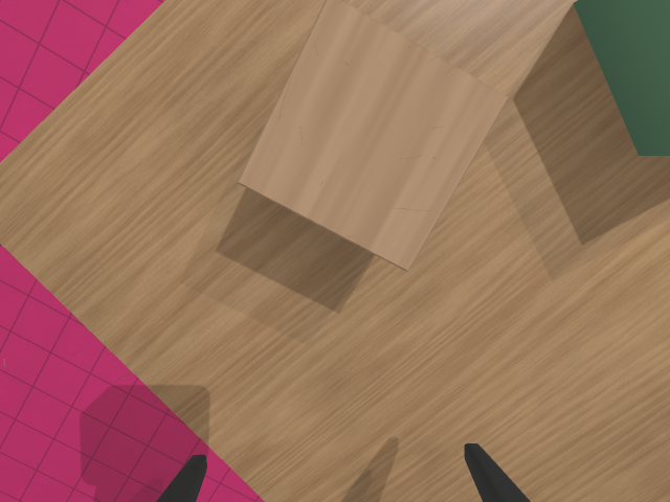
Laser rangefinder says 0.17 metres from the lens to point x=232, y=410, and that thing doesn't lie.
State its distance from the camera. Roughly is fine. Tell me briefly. Depth: 0.17 metres.
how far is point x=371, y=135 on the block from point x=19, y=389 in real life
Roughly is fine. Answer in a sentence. It comes to 0.16 metres.
